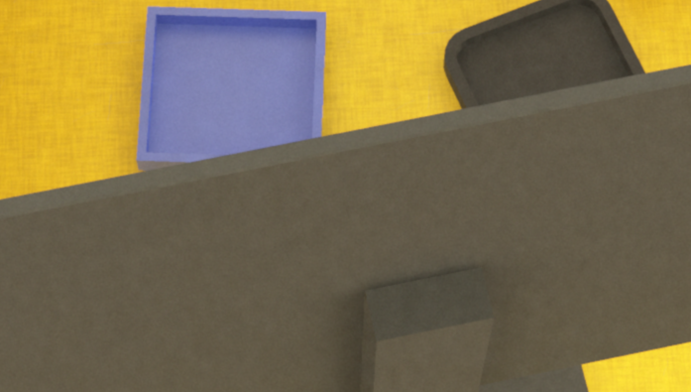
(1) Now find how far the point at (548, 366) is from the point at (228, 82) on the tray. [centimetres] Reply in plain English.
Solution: About 28.8 cm.
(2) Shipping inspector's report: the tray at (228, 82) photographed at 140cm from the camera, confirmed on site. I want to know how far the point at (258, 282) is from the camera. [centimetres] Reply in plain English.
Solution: That's 101.2 cm.
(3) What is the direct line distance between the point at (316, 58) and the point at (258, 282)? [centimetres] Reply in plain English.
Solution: 40.1 cm
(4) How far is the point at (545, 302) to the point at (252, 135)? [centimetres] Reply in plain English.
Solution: It comes to 31.4 cm.
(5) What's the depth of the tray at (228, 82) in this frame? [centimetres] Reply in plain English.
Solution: You said it's 140 cm.
